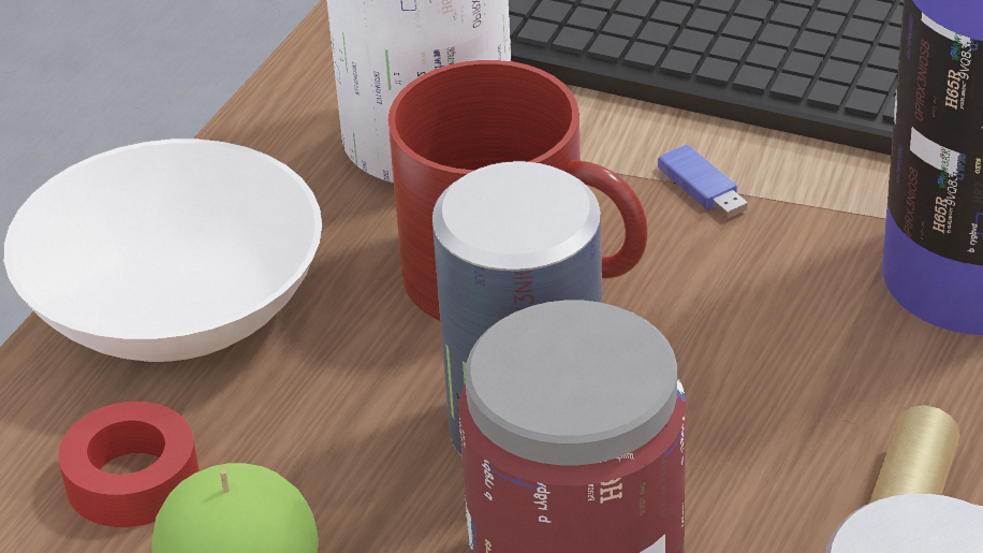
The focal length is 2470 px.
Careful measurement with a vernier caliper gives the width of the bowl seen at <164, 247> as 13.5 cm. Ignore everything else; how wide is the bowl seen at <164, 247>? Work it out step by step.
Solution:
Physical span = 13.5 cm (your figure)
No estimate is needed, so the answer is 13.5 cm.
